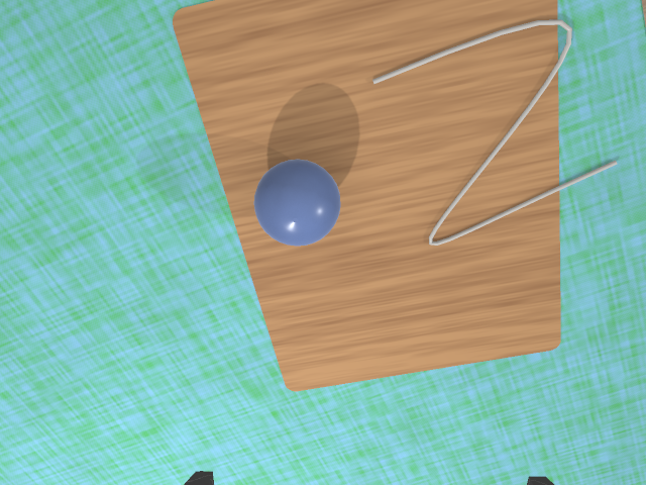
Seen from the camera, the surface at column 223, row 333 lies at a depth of 49.1 cm.
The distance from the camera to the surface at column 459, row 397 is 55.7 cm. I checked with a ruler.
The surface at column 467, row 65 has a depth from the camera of 40.6 cm.
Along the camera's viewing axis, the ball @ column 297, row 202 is 38.4 cm out.
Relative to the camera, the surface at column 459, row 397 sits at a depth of 55.7 cm.
